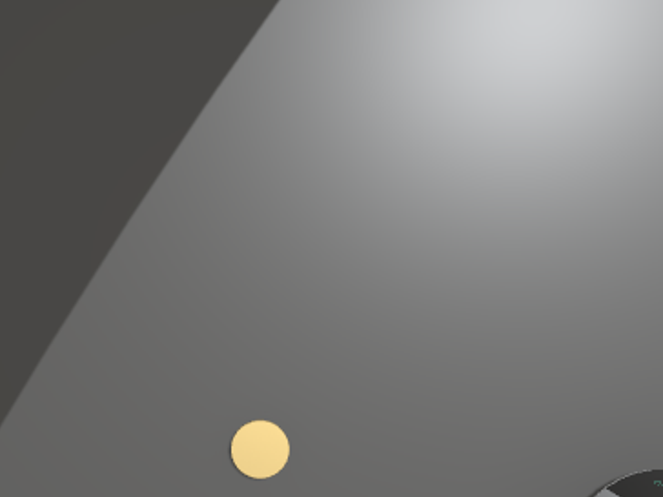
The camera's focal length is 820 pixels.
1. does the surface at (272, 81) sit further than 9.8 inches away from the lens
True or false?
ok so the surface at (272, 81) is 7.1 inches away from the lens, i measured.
false
